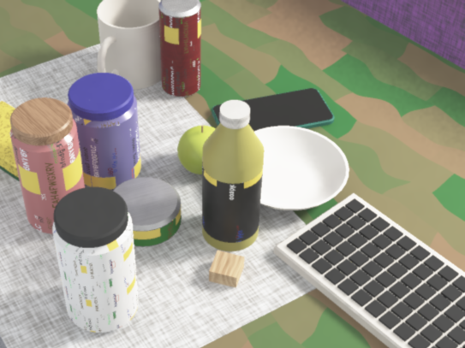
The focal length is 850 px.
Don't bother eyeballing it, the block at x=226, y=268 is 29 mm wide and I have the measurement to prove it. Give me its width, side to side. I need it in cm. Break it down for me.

Actual size = 2.9 cm (your figure)
There's nothing to calculate: the width is 2.9 cm.
